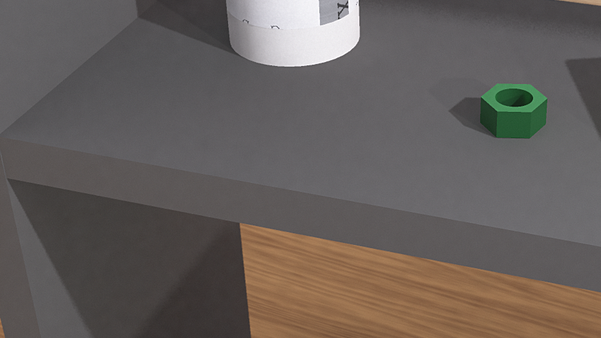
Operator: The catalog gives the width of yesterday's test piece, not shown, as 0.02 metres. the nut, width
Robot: 0.022 metres.
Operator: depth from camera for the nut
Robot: 0.417 metres.
